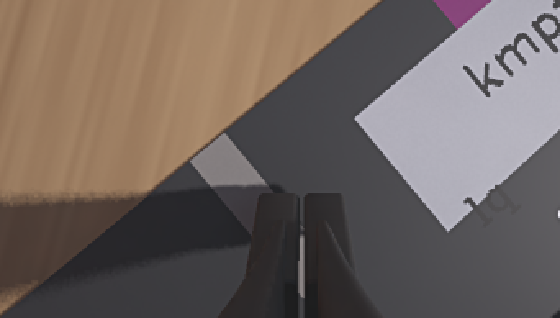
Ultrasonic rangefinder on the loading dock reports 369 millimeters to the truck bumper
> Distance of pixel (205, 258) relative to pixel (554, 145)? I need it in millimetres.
91
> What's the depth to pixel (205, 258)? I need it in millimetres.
146
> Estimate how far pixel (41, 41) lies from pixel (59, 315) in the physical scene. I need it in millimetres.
63
